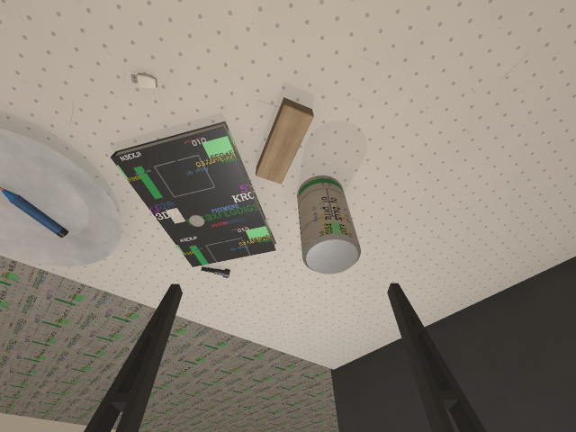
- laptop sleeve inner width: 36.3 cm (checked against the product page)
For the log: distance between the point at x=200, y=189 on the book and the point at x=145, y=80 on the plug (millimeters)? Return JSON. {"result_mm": 138}
